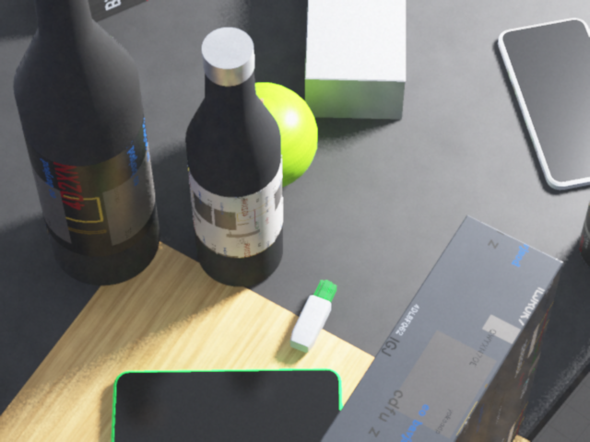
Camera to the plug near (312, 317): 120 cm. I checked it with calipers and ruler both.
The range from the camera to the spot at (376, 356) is 95 cm.
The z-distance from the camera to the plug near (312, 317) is 120 cm.
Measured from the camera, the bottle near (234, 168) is 110 cm away.
